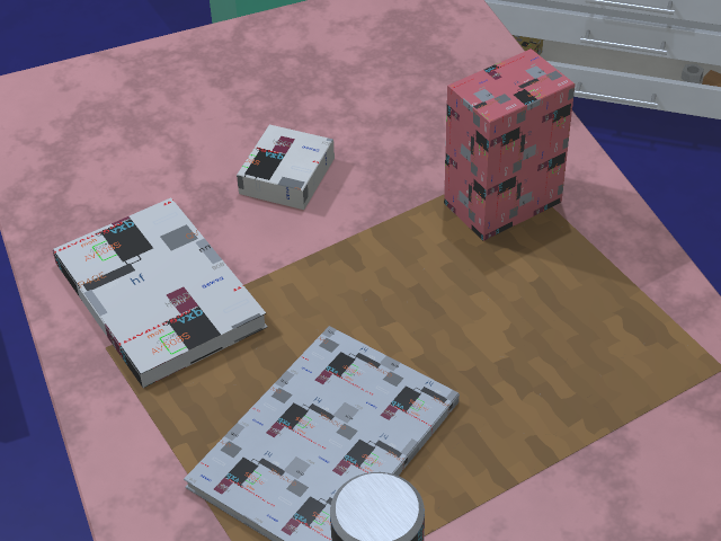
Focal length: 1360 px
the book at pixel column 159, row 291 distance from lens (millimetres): 1235
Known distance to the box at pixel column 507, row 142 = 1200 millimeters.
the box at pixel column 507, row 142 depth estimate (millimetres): 1200
